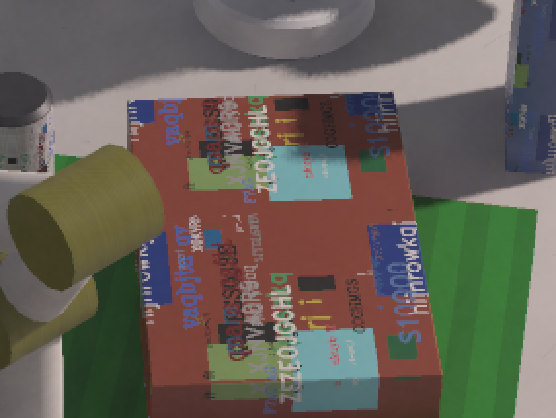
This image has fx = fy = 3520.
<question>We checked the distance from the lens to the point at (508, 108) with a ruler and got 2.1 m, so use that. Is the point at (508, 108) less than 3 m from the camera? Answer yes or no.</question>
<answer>Yes.</answer>
